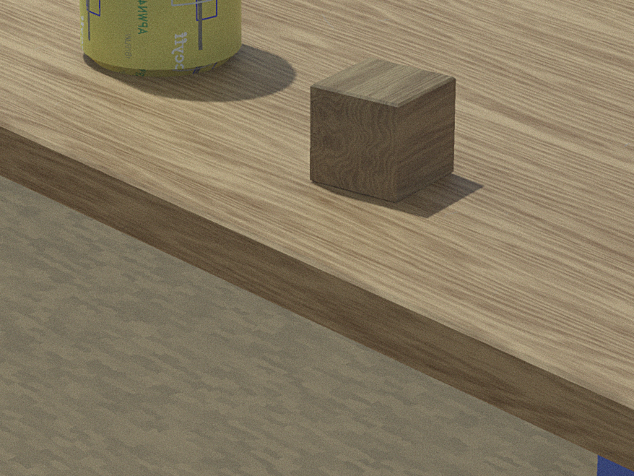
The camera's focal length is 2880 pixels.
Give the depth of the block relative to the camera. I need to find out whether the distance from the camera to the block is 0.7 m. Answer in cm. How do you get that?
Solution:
True size ≈ 6.9 cm
Opposite edges: (309, 128), (454, 132)
Size in pixels = sqrt((454 - 309)^2 + (132 - 128)^2) = 145 px
Distance from the camera = focal length * true size / size in pixels = 2880 * 6.9 / 145 = 137.0 cm
